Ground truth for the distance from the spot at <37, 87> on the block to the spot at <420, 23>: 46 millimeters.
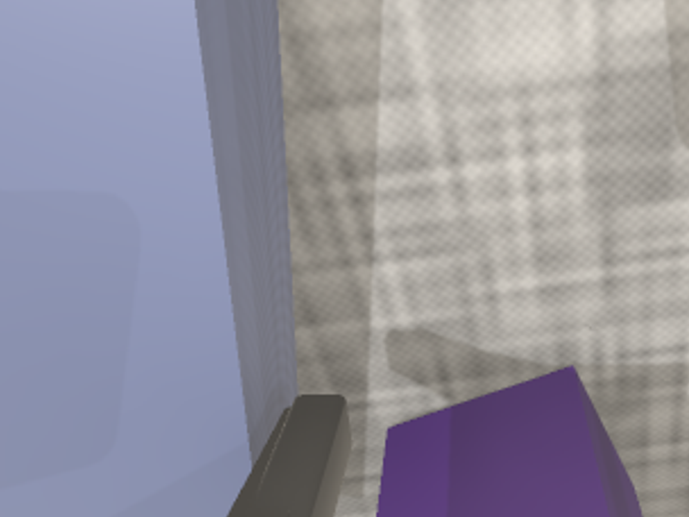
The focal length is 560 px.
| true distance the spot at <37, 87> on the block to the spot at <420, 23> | 46 millimeters |
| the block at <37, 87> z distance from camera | 64 millimeters |
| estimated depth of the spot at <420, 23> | 79 millimeters |
